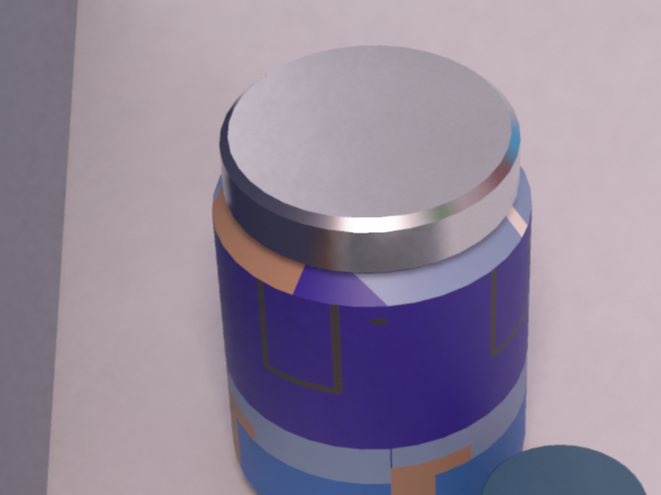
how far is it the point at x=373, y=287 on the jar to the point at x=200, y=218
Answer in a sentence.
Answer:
The Euclidean distance from the point at x=373, y=287 on the jar to the point at x=200, y=218 measures 0.152 metres.
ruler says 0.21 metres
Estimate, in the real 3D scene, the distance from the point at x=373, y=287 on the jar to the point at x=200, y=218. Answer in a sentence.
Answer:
Going straight from the point at x=373, y=287 on the jar to the point at x=200, y=218 covers 0.21 metres.
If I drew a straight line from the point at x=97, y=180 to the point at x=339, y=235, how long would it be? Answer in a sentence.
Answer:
Taking depth into account, the point at x=97, y=180 and the point at x=339, y=235 are 0.25 metres apart.
